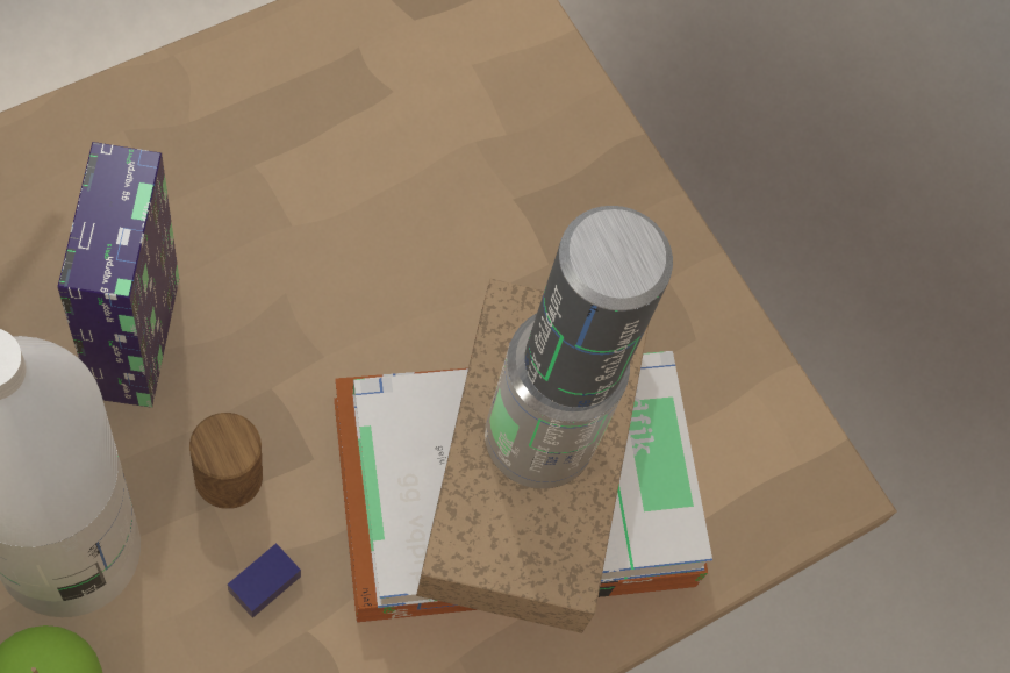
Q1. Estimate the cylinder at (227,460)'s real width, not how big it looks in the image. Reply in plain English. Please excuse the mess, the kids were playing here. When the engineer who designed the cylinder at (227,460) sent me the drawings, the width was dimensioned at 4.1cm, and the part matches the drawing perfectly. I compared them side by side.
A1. The stated value is 4.1cm.

